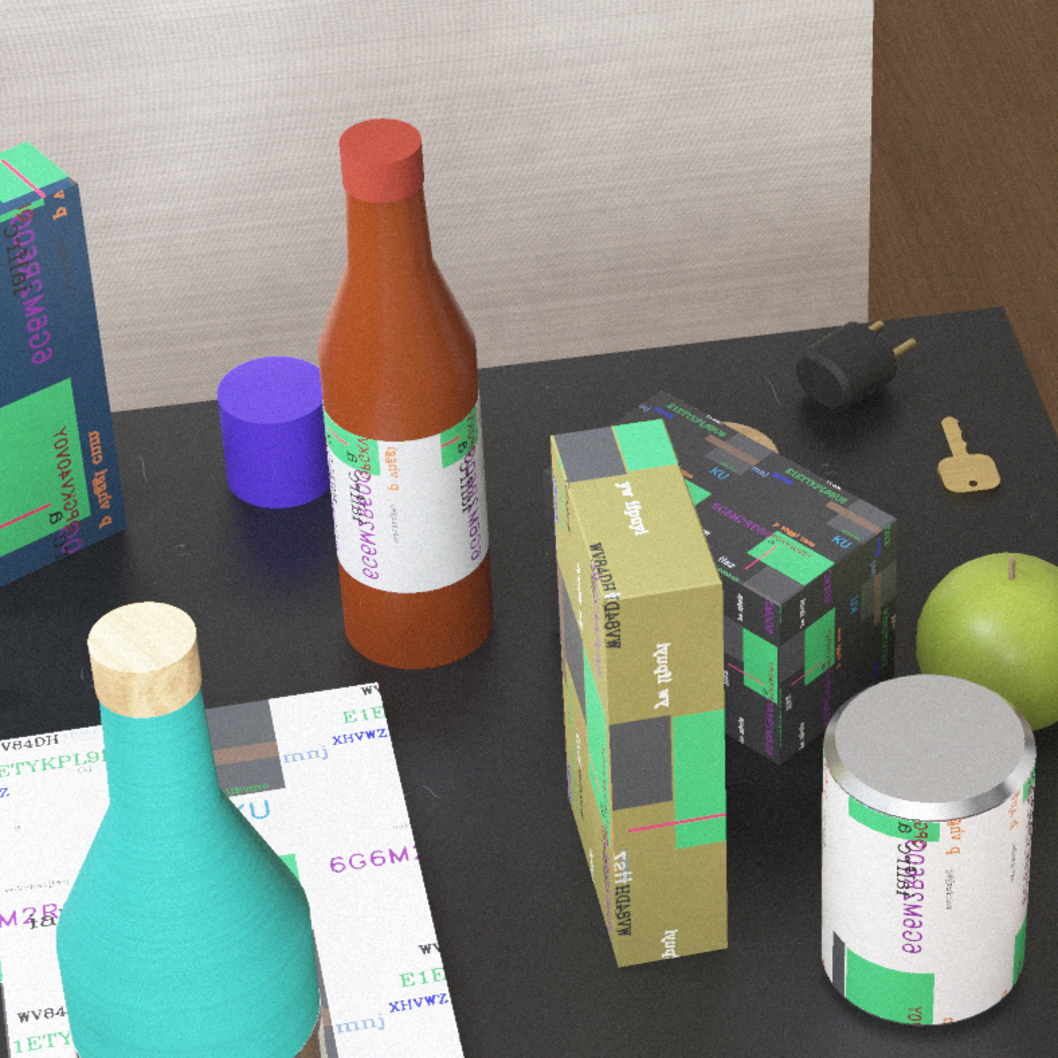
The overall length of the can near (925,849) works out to 0.13 m.
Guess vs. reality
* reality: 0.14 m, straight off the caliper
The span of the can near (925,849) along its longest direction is 0.14 m.
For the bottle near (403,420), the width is 0.07 m.
